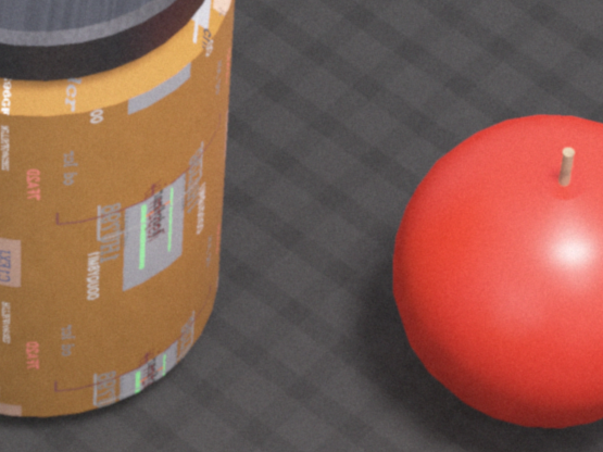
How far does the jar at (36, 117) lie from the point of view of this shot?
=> Approximately 0.881 m
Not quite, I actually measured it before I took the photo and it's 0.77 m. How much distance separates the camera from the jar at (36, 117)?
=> 0.77 m
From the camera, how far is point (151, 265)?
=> Approximately 0.817 m
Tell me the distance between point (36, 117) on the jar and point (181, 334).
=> Approximately 0.089 m
